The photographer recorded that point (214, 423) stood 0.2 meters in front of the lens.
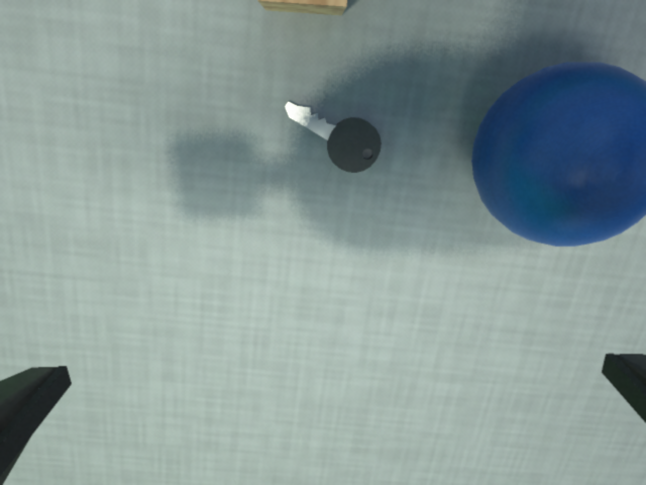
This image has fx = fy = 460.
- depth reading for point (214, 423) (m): 0.2
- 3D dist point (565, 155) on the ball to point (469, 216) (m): 0.06
